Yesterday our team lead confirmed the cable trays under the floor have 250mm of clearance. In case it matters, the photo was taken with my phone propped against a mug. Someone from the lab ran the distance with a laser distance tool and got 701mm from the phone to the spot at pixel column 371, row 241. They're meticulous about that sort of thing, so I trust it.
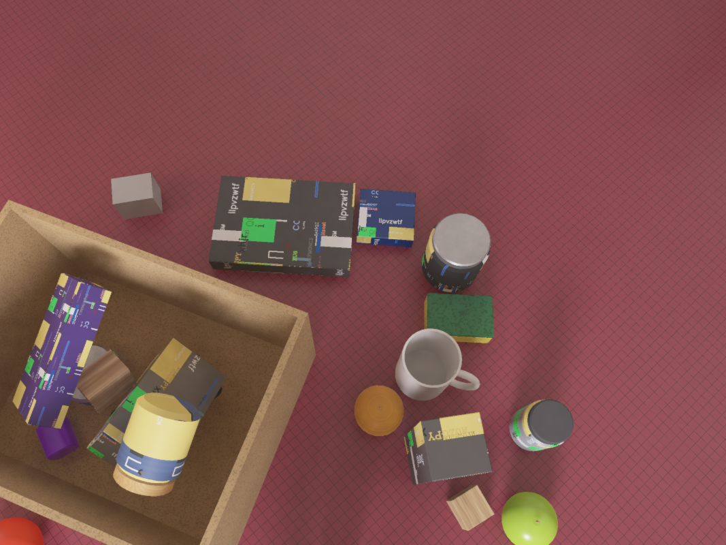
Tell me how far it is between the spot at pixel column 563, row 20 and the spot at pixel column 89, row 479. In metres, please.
Straight line: 0.809 m.
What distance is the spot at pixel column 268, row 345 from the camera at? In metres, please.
That's 0.663 m.
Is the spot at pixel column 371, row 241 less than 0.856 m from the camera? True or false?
true
